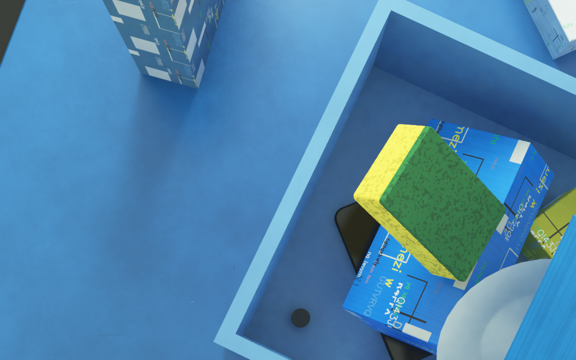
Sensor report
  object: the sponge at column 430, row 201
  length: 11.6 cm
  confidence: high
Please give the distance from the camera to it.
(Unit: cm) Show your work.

Actual size ≈ 11.6 cm (your figure)
Endpoints: (381, 151), (483, 250)
Size in the image = √((483 - 381)² + (250 - 151)²) = 142 px
Focal length ≈ 1060 px
Distance = focal length · actual size / size in the image = 1060 · 11.6 / 142 = 86.6 cm
